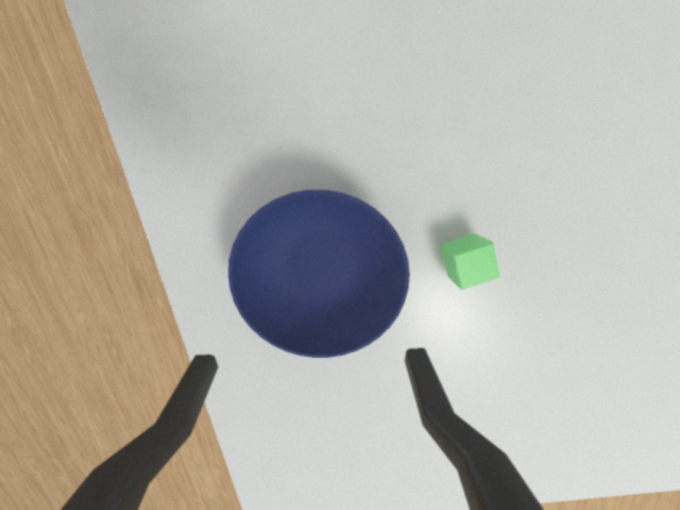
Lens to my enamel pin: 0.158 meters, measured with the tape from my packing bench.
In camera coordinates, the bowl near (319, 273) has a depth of 0.255 meters.
